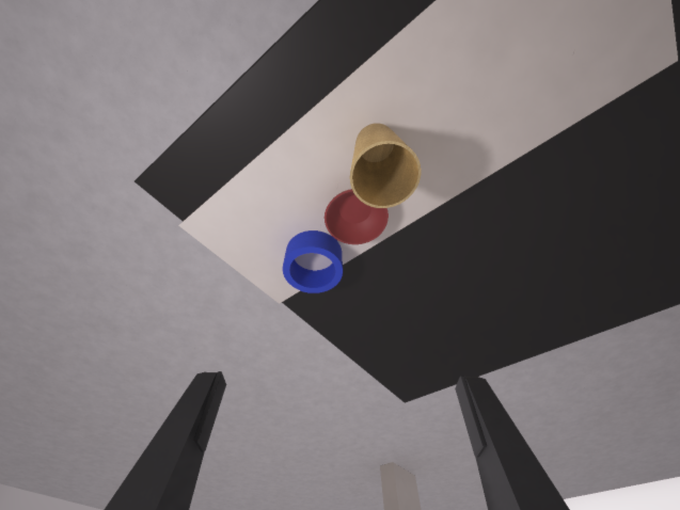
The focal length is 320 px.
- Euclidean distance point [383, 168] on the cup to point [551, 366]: 201 cm
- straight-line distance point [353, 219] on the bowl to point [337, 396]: 181.5 cm
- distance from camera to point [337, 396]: 205.4 cm
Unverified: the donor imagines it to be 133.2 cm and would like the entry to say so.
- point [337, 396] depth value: 205.4 cm
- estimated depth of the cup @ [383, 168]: 44.5 cm
